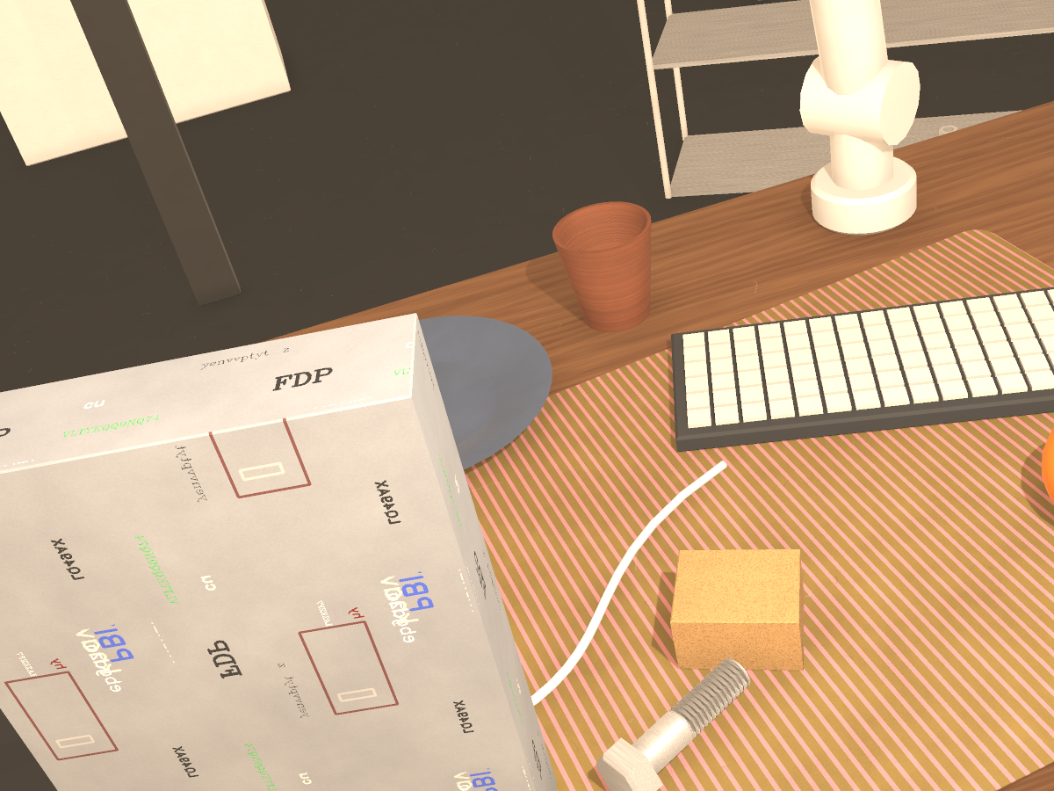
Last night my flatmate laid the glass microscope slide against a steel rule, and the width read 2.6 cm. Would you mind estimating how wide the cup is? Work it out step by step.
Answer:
Depth ≈ 95.9 cm
Edge pixels: (564, 266), (650, 266)
Size in the image = 650 − 564 = 86 px
Focal length ≈ 1220 px
True size = depth × size in the image / focal length = 95.9 × 86 / 1220 = 6.8 cm
